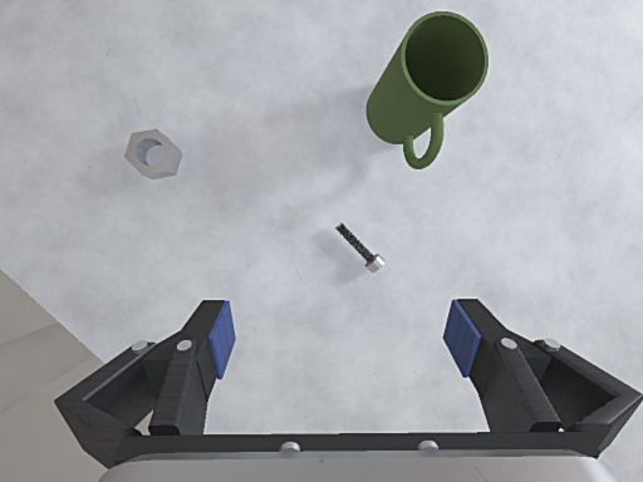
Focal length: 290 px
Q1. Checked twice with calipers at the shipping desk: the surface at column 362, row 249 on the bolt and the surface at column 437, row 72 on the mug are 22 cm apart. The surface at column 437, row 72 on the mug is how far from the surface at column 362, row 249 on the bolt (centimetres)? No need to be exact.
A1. 22

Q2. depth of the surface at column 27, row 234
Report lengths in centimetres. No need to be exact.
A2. 34

